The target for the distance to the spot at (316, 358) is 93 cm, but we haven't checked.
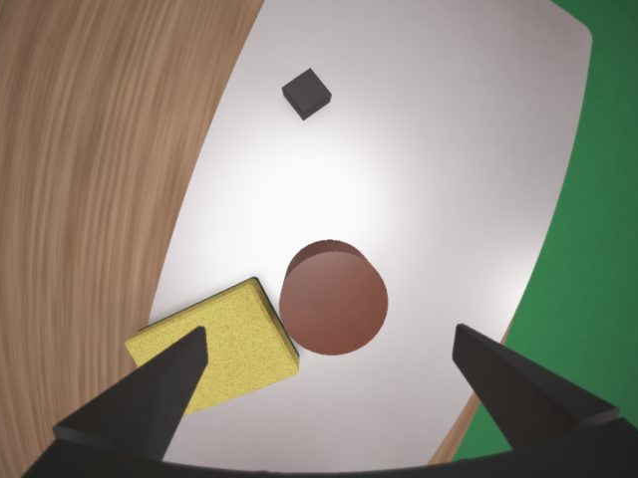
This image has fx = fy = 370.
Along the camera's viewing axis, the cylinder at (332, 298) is 20 cm out.
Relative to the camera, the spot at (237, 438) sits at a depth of 26 cm.
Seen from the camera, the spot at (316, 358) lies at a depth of 25 cm.
